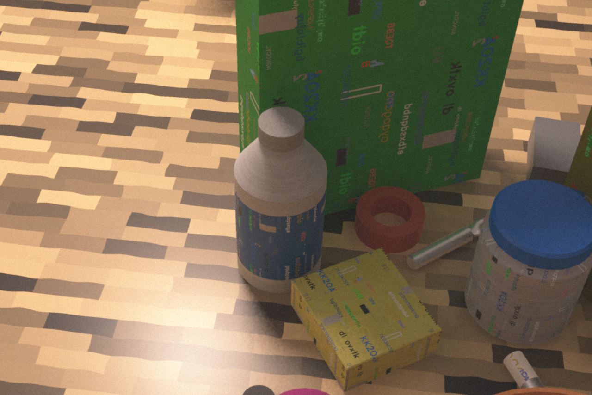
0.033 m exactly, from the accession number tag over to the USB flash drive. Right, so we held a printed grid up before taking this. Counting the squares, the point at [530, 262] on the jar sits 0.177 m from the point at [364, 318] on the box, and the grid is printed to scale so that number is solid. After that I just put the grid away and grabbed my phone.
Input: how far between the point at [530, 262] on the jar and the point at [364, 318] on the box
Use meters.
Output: 0.177 m
